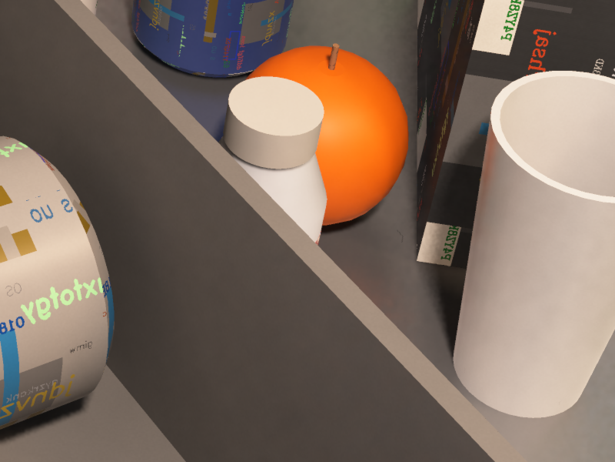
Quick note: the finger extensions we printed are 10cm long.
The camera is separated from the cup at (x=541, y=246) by 60.7cm.
